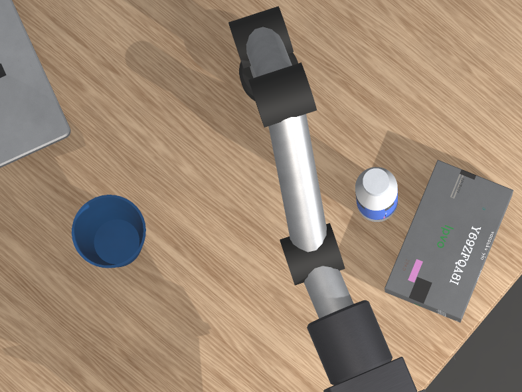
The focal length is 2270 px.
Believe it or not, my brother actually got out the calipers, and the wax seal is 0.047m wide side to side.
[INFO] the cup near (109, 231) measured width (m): 0.09
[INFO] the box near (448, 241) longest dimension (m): 0.17
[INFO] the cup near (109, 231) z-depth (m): 2.68
